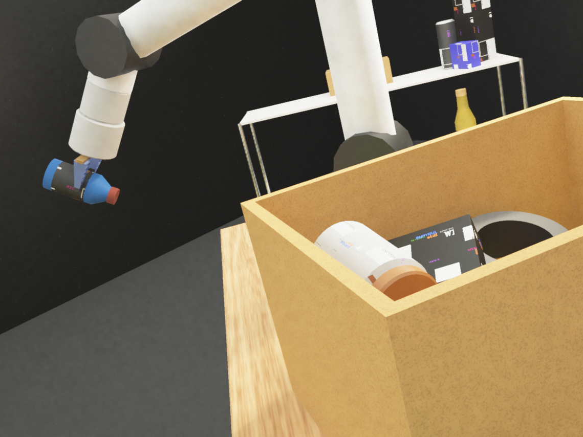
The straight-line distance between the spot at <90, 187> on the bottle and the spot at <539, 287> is 34 in.
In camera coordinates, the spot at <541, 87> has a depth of 153 in.
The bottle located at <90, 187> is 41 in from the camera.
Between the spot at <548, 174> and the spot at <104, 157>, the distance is 28 in.
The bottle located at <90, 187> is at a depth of 41 in.
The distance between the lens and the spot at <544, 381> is 14 in.
